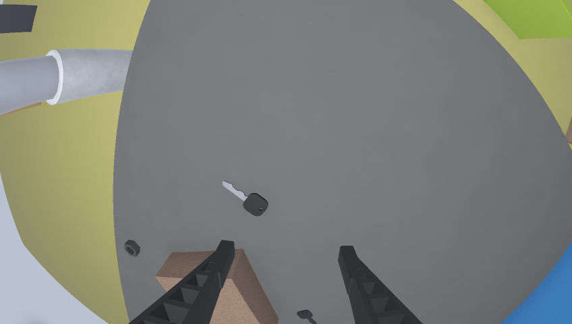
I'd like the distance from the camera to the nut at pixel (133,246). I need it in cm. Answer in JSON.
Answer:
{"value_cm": 30.8}
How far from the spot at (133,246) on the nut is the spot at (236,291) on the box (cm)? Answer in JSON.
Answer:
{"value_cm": 20.3}
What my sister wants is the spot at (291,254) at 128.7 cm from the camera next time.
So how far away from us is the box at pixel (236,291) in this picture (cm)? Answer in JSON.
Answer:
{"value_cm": 24.3}
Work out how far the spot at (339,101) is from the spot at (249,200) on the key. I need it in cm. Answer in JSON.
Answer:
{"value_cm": 14.4}
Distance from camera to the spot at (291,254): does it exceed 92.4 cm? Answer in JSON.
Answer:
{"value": false}
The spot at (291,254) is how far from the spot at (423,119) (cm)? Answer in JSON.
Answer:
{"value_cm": 22.5}
